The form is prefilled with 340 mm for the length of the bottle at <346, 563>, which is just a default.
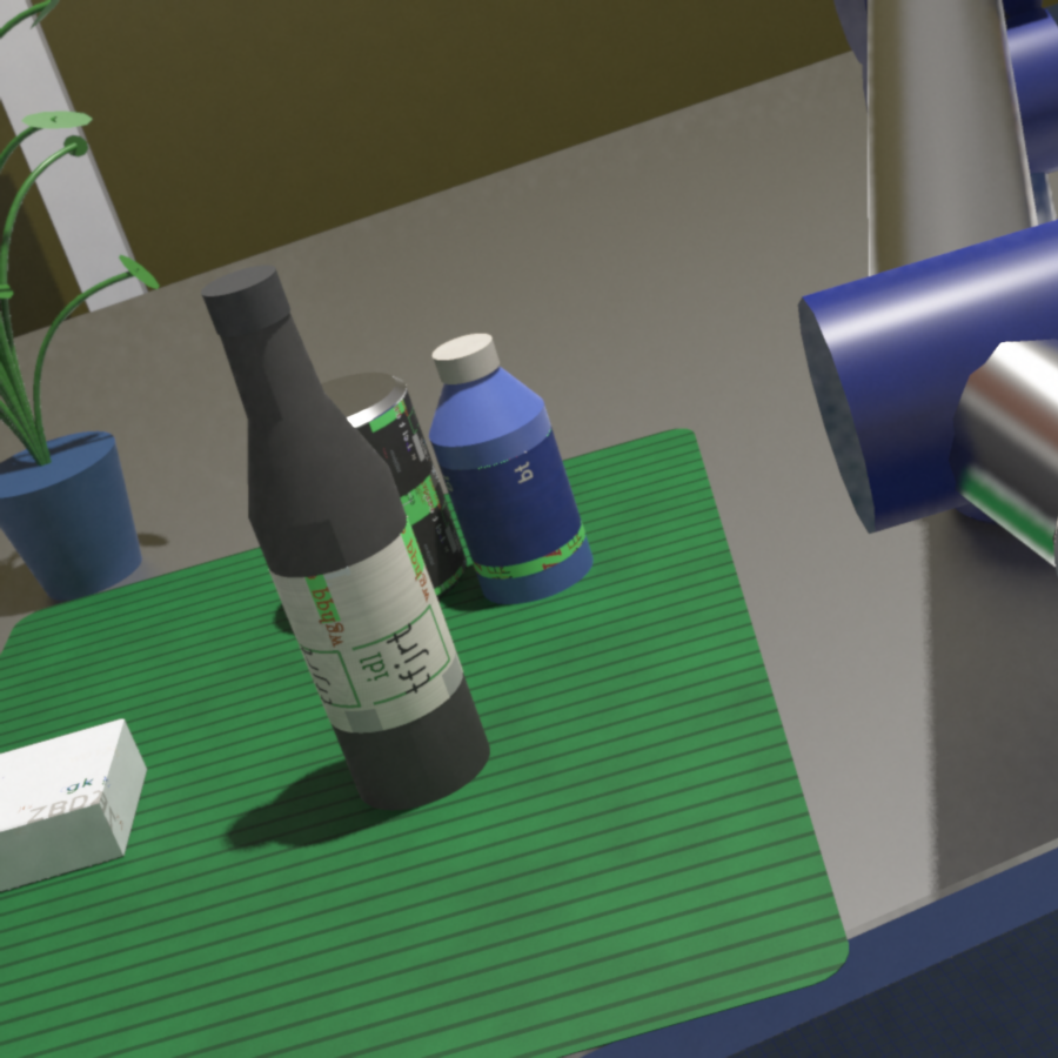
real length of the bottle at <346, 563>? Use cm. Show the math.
Distance ≈ 78.5 cm
Edges: (231, 272), (439, 798)
Apparent size = sqrt((439 - 231)^2 + (798 - 272)^2) = 566 px
Focal length ≈ 1940 px
Real size = distance * apparent size / focal length = 78.5 * 566 / 1940 = 22.9 cm
